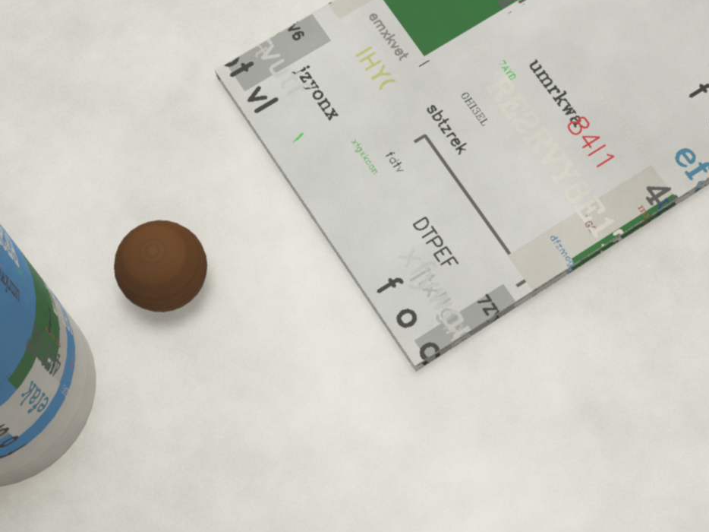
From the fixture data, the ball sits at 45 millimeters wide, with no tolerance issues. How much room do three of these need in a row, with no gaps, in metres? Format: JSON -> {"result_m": 0.135}
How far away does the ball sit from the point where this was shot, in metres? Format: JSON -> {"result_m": 0.823}
